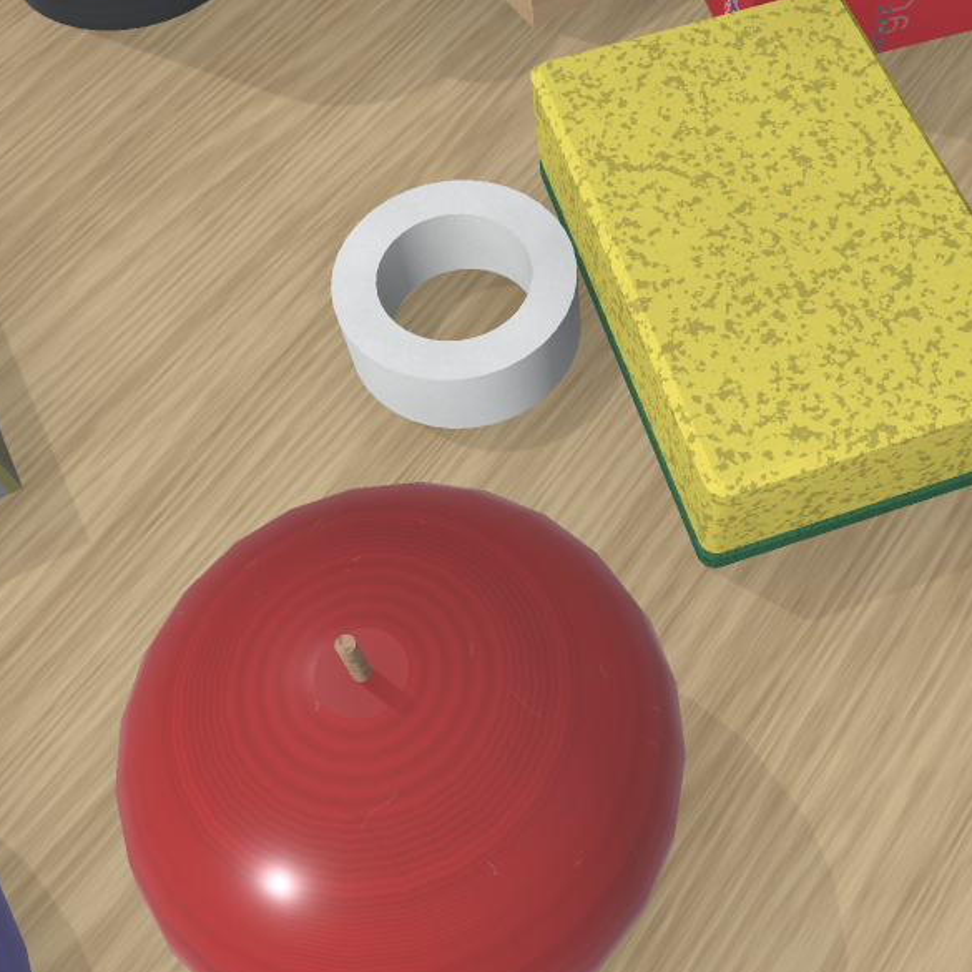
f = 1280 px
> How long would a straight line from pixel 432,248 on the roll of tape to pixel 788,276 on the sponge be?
8.1 cm.
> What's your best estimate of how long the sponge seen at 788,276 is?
11.2 cm.
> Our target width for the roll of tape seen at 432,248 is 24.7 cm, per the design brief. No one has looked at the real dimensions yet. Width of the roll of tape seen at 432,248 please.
4.9 cm.
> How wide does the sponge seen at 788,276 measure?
7.4 cm.
